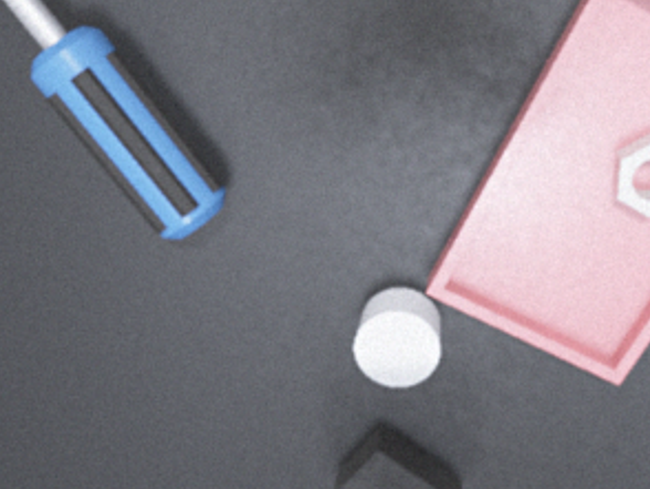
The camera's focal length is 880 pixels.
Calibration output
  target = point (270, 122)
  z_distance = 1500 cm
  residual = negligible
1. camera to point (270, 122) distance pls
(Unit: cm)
I think there's been a mix-up: it looks like 27 cm, not 1500 cm.
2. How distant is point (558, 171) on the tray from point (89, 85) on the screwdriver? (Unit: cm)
around 13 cm
